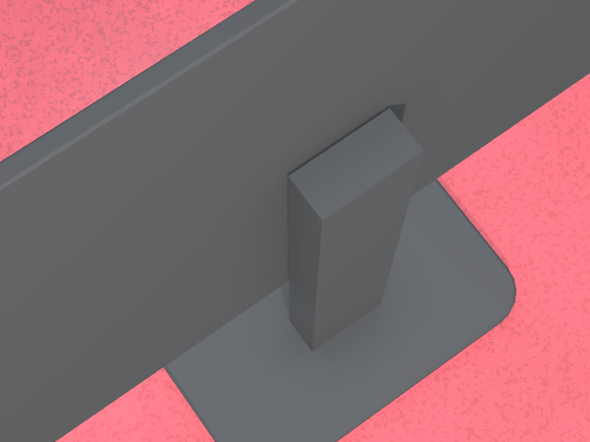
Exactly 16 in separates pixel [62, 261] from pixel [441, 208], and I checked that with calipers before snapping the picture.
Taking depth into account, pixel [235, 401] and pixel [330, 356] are 2.6 in apart.
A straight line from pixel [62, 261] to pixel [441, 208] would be 16 in long.
